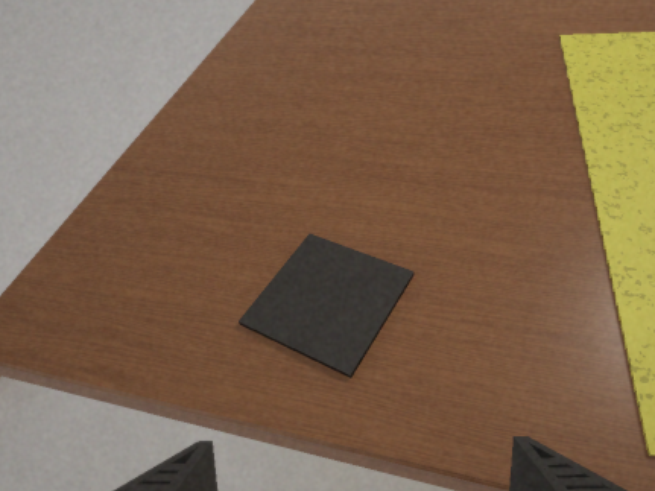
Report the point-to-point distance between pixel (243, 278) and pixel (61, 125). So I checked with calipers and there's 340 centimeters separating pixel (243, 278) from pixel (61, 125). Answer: 340 centimeters
